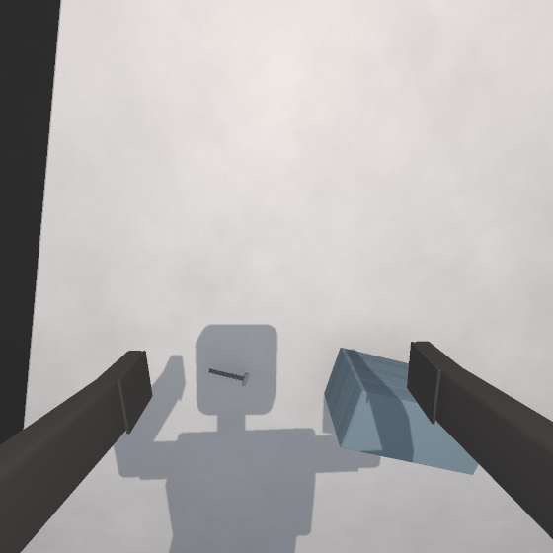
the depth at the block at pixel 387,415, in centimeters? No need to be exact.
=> Its depth is about 18cm.
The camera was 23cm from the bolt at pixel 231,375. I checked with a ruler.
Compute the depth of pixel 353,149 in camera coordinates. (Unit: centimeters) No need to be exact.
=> 20cm.
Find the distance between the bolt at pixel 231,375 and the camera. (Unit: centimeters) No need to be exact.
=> That's 23cm.
